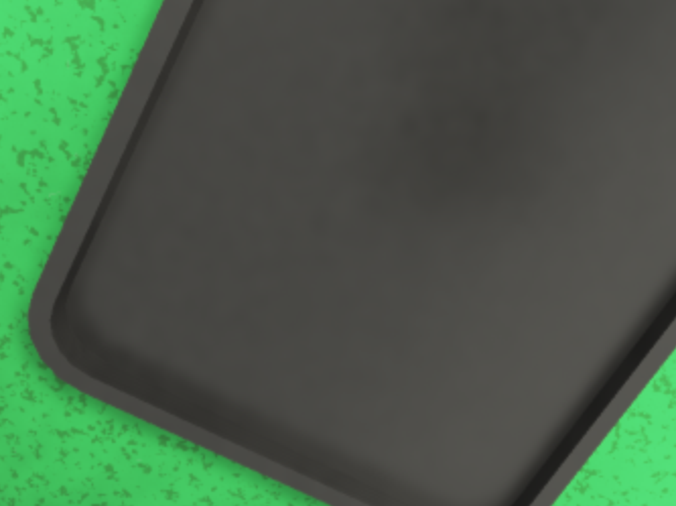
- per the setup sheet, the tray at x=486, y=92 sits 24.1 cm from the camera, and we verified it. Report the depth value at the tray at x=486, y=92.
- Using the given value, 24.1 cm.
